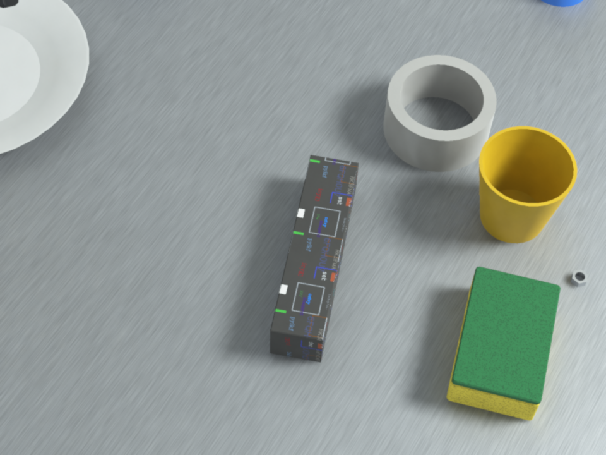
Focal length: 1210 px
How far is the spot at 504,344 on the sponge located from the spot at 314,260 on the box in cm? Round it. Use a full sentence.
Measured in 3D, the distance from the spot at 504,344 on the sponge to the spot at 314,260 on the box is 17 centimetres.
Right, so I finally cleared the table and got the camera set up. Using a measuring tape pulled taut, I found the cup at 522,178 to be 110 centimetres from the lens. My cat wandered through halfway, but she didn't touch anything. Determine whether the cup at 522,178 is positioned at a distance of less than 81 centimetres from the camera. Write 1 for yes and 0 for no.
0
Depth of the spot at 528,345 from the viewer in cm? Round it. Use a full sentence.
The distance from the camera to the spot at 528,345 is 99 centimetres.
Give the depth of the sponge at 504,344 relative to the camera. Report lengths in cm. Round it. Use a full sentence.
Relative to the camera, the sponge at 504,344 sits at a depth of 99 centimetres.
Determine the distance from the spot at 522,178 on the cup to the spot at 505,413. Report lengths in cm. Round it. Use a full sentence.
The direct distance between the spot at 522,178 on the cup and the spot at 505,413 works out to 23 centimetres.
